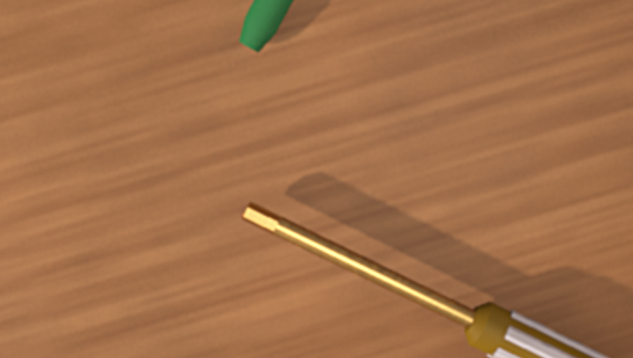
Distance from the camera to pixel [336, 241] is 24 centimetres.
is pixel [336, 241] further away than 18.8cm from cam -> yes
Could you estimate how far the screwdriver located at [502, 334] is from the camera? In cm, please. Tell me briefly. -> Depth: 22.4cm.
